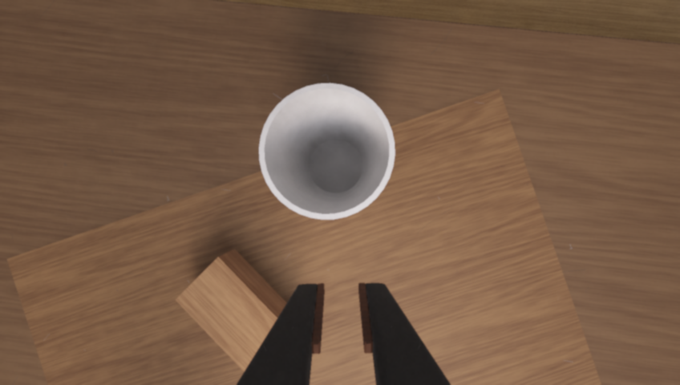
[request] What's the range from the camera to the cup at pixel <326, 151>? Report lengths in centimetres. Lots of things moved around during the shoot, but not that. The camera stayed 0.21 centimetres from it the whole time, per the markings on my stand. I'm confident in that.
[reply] I think there's been a mix-up: it looks like 27.4 centimetres, not 0.21 centimetres.
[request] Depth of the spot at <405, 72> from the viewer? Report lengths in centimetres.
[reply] 27.6 centimetres.
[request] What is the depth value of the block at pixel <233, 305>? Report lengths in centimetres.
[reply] 24.7 centimetres.
